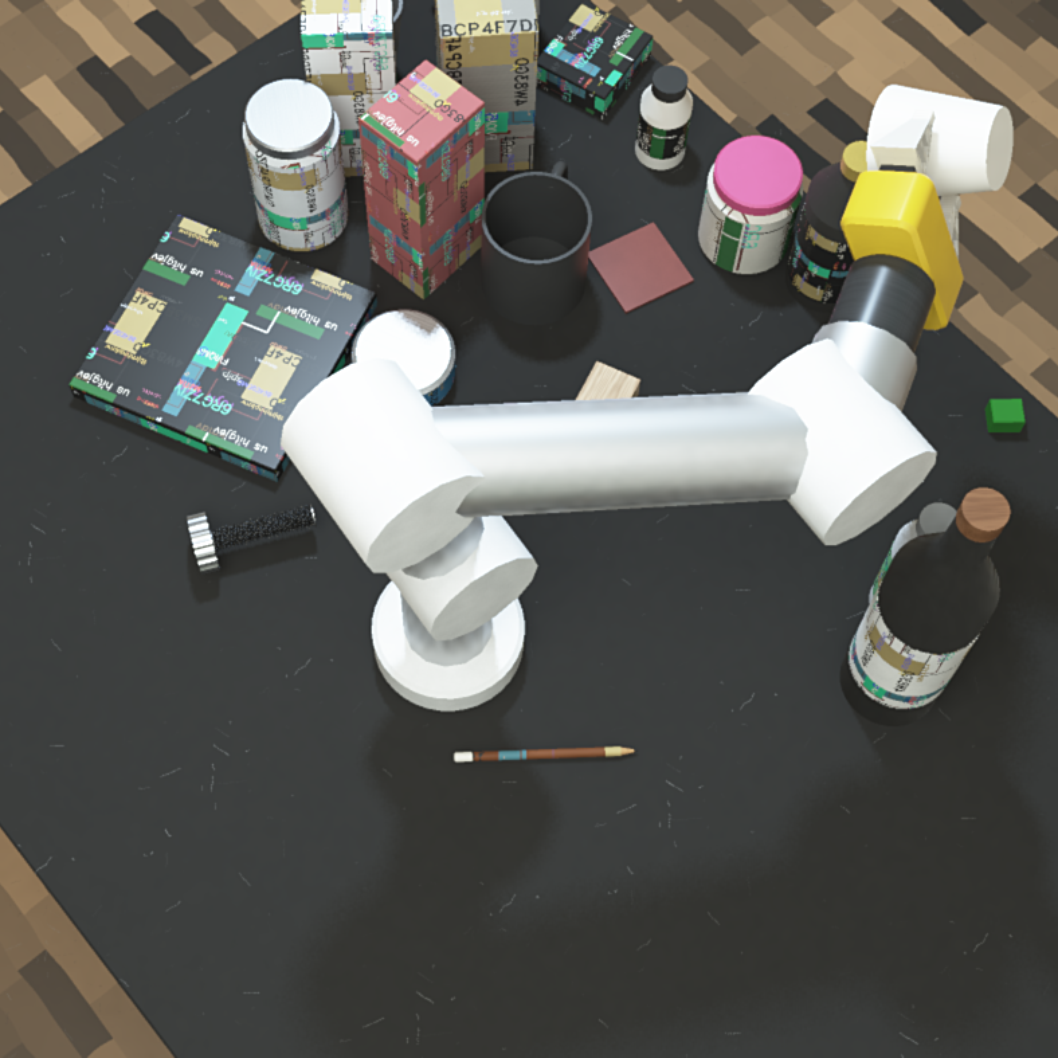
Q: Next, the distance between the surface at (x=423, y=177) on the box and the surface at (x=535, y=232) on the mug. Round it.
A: 0.2 meters
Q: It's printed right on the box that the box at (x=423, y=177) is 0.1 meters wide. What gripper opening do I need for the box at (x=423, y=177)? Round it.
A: 0.1 meters
